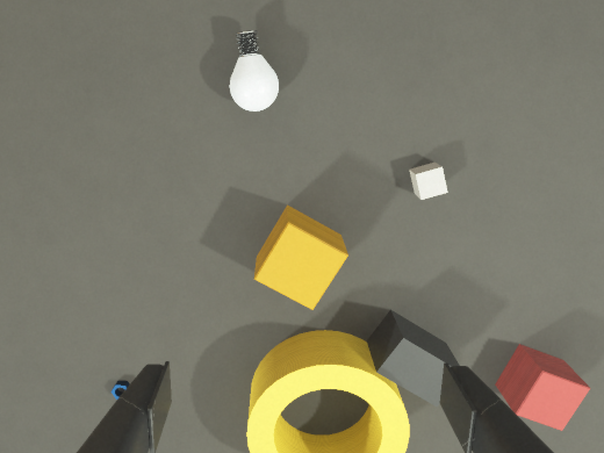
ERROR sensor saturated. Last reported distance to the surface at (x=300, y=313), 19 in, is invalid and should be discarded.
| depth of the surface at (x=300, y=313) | 15 in |
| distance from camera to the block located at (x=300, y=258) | 13 in |
